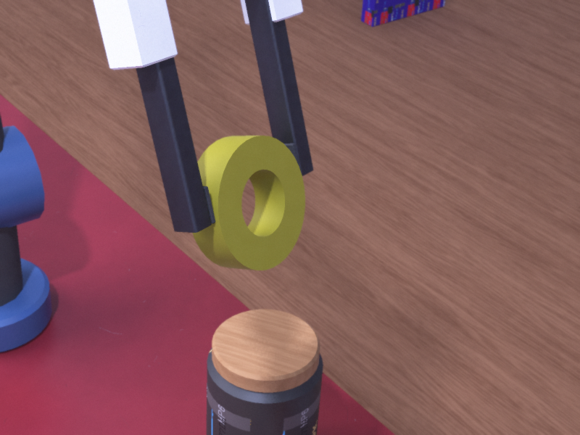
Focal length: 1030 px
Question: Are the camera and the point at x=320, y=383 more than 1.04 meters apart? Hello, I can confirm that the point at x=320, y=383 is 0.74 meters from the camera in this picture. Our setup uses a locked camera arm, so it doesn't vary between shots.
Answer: no

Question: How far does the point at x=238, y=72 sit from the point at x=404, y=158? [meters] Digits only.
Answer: 0.598

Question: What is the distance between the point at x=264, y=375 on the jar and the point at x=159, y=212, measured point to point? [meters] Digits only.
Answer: 1.568

